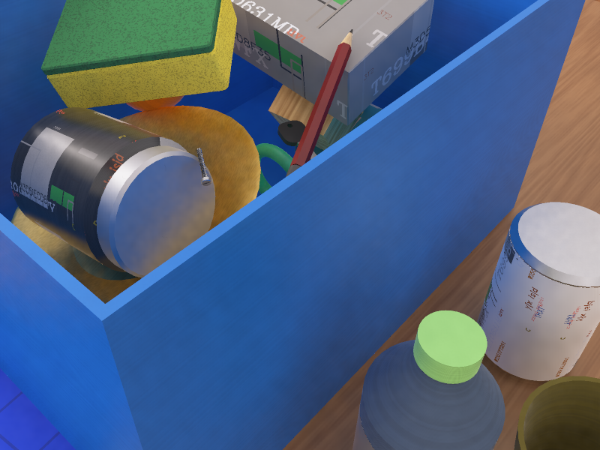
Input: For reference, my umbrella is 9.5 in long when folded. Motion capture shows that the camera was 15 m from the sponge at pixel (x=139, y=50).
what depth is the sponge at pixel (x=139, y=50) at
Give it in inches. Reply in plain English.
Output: That 15 m doesn't fit this picture. I'd estimate 15.2 in.
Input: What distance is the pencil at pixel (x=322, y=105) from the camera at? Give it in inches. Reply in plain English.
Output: The pencil at pixel (x=322, y=105) sits about 15.3 in away.
